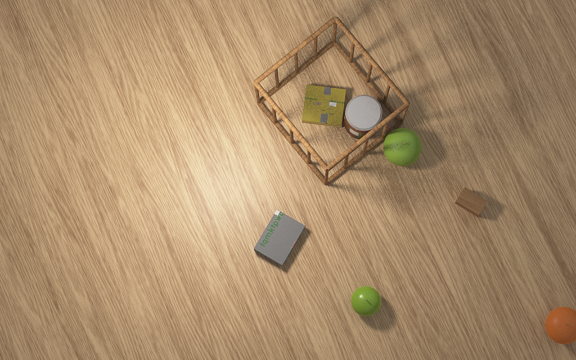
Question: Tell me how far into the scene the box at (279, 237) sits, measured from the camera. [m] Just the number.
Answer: 2.86

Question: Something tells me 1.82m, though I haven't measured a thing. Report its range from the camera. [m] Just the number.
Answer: 2.86

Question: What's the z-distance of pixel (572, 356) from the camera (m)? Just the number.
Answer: 2.85

